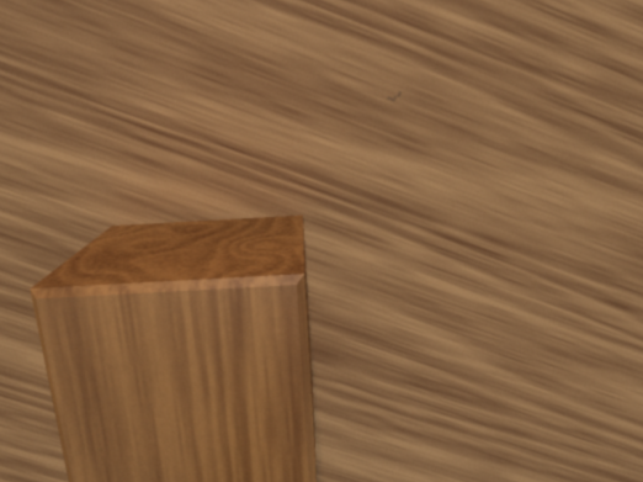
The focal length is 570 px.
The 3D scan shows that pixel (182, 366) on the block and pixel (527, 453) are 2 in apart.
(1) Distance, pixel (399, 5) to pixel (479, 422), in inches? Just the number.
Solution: 2
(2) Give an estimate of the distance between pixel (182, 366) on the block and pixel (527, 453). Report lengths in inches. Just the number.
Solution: 2
